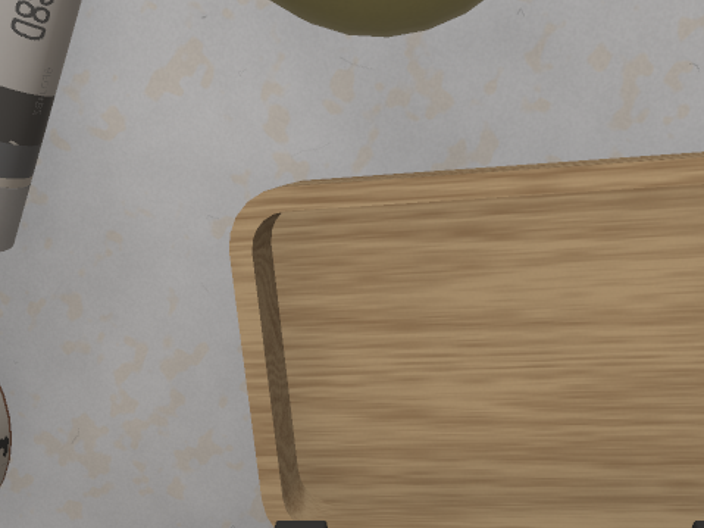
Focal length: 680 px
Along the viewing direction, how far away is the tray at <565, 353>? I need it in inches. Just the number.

6.2

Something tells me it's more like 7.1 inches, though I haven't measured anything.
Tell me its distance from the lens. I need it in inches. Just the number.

6.2

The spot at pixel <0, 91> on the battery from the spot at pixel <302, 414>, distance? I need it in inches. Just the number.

4

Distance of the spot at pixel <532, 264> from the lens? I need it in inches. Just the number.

6.1

